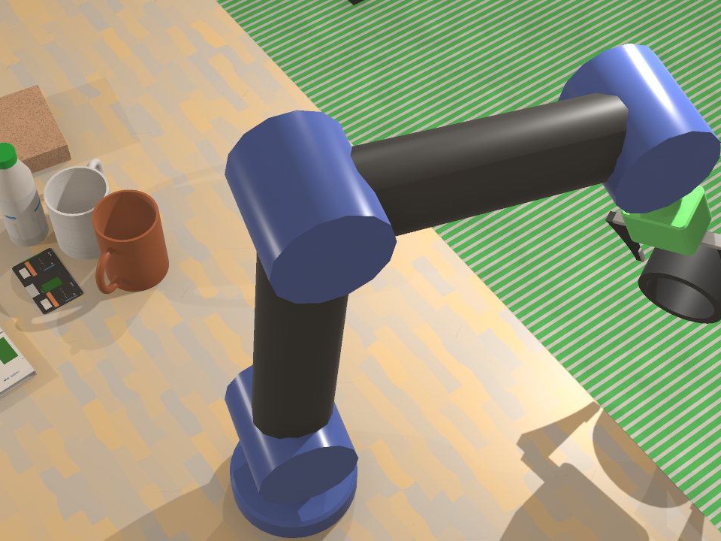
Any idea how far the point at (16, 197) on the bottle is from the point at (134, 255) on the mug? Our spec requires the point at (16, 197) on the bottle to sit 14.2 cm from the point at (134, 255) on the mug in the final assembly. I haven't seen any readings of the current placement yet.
About 15.9 cm.

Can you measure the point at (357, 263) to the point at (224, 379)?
About 50.3 cm.

